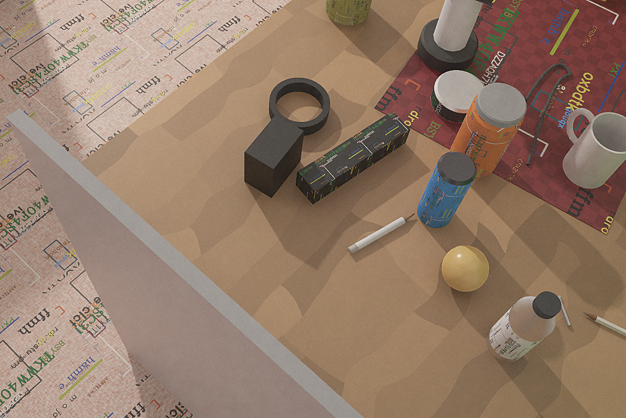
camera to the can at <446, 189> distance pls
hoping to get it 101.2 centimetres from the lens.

92.8 centimetres

